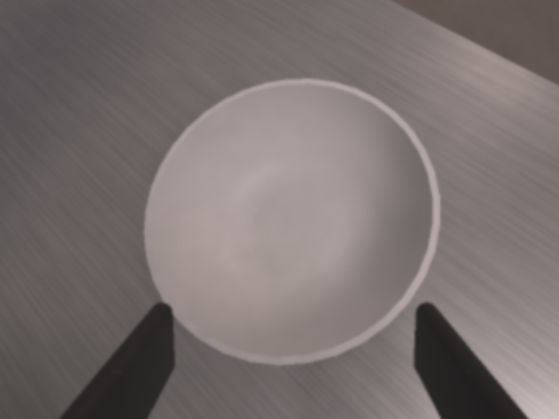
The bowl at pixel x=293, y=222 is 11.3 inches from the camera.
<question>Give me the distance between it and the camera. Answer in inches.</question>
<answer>11.3</answer>
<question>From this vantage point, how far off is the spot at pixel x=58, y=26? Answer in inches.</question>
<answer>16.3</answer>
